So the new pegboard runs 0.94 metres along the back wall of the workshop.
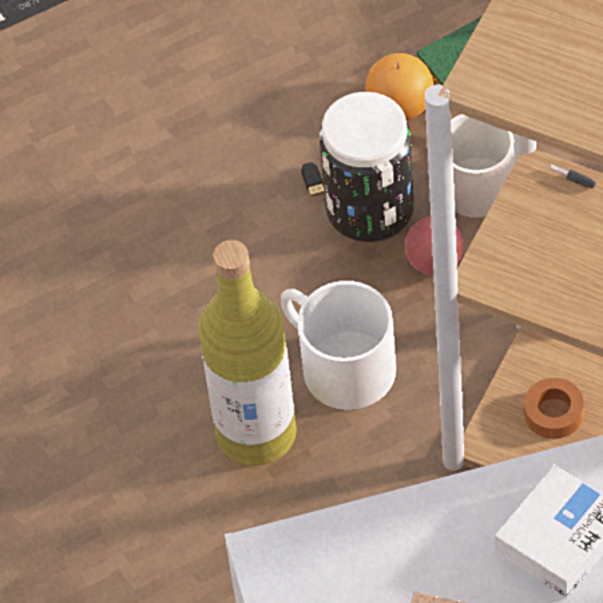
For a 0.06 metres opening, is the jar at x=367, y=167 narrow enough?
no
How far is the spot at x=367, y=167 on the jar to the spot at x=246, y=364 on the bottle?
0.28 metres
